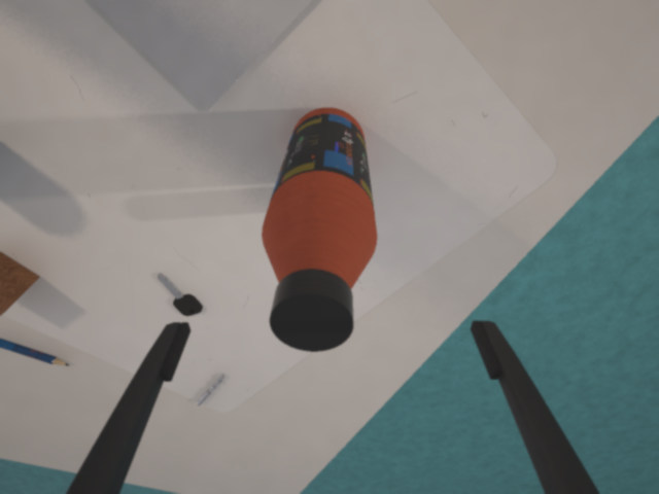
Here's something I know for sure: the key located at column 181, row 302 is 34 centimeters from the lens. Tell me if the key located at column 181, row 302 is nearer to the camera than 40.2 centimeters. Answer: yes
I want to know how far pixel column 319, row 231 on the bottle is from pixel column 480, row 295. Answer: about 24.3 centimeters
